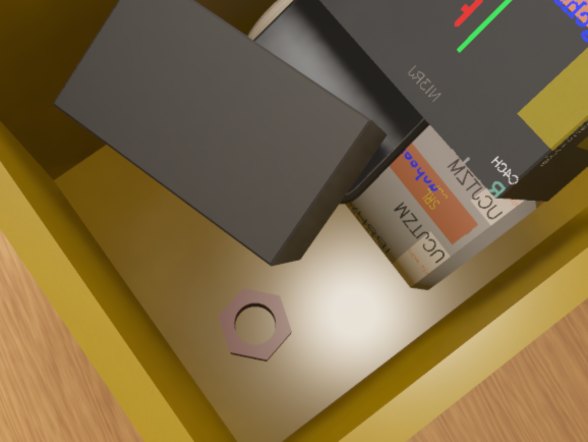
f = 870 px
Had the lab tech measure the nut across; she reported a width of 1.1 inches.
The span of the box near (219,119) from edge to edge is 2 inches.
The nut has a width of 1.1 inches.
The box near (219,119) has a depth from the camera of 9.9 inches.
